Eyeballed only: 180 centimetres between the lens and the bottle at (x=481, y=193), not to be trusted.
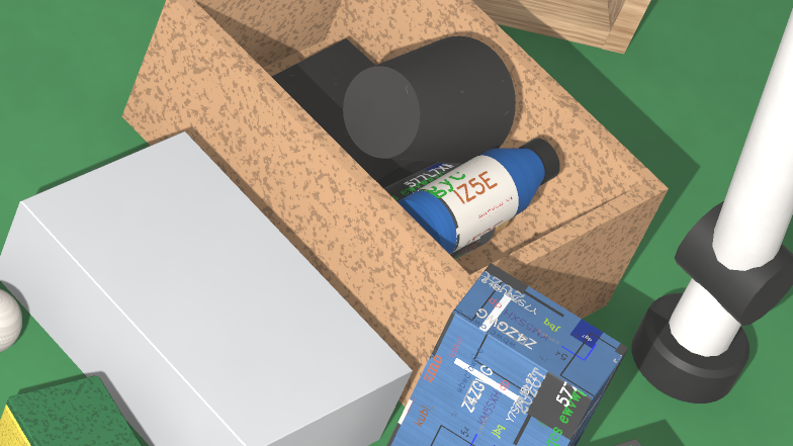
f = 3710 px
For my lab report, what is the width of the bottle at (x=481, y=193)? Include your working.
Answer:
Depth ≈ 246.5 cm
Opposite edges: (467, 161), (503, 223)
Size in the image = √((503 - 467)² + (223 - 161)²) = 72 px
Actual size = depth × size in the image / focal length = 246.5 × 72 / 3710 = 4.8 cm
